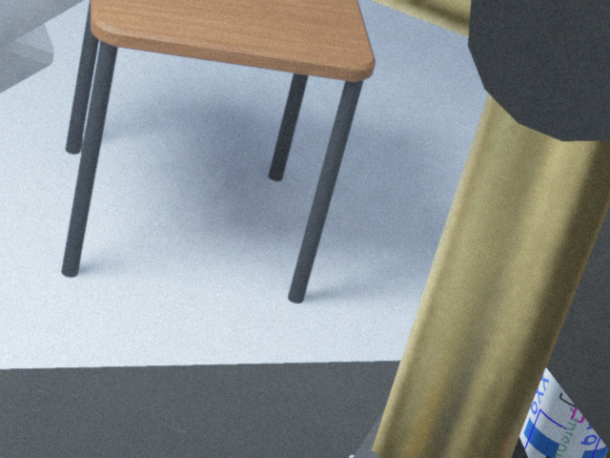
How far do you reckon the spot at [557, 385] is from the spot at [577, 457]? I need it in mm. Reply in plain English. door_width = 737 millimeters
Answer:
Roughly 54 millimeters in a straight line.
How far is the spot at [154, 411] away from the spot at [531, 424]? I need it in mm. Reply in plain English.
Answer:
Somewhere around 254 millimeters.
